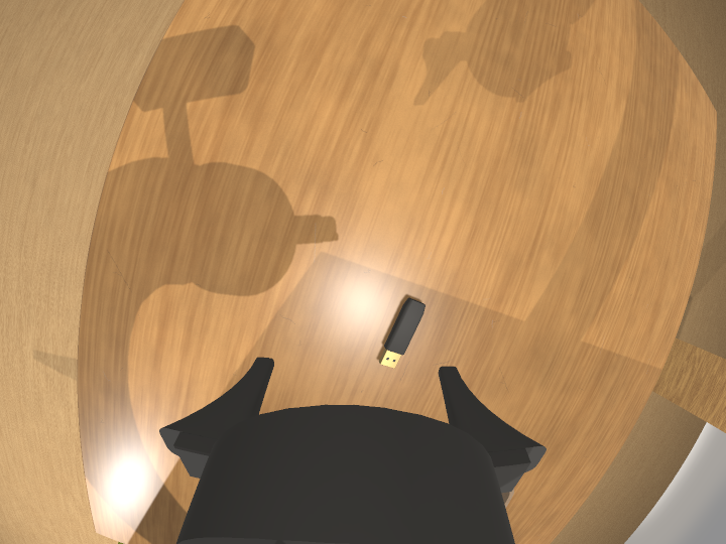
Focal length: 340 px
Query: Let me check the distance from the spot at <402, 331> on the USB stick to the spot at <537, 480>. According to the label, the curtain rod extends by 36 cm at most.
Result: Approximately 29.5 cm
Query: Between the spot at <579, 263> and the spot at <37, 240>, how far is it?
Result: Approximately 127.2 cm
